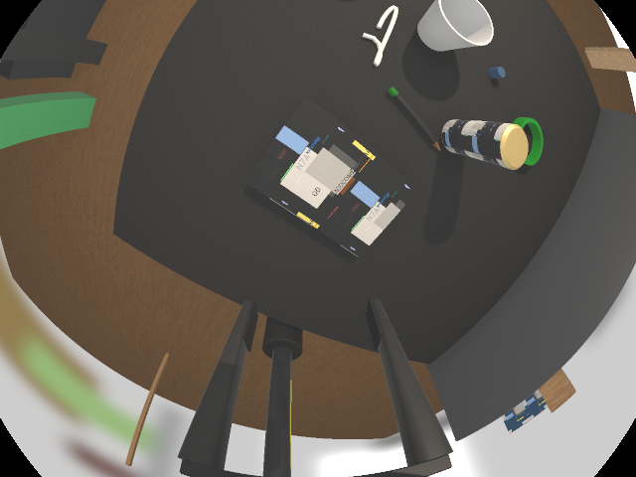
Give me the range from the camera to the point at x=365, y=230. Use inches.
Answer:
Approx. 13 inches.
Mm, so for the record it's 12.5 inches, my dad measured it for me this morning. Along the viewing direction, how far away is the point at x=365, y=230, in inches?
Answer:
12.5 inches.
